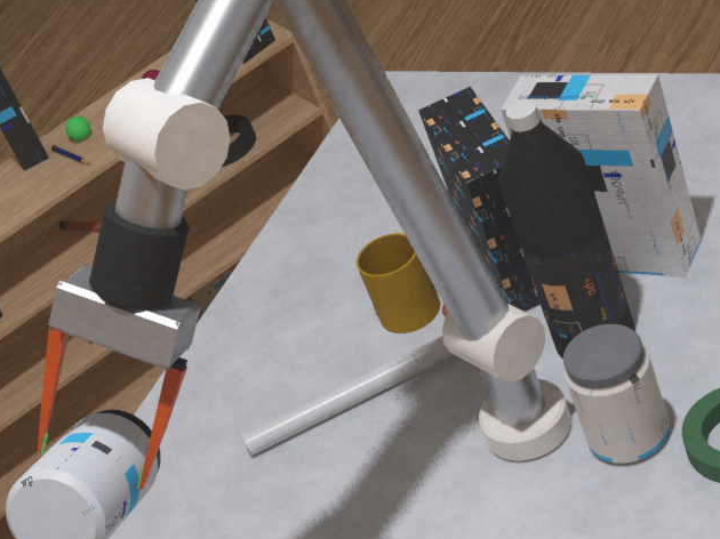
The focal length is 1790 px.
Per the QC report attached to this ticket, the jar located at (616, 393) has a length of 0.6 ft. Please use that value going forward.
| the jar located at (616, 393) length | 0.6 ft |
